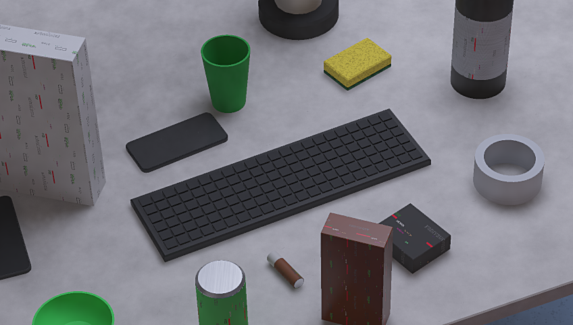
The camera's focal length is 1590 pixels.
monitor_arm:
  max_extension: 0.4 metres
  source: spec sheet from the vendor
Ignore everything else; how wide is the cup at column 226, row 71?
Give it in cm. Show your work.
Depth: about 244.3 cm
Edge pixels: (205, 73), (248, 73)
Size in the image = 248 - 205 = 43 px
Real size = depth * size in the image / focal length = 244.3 * 43 / 1590 = 6.6 cm
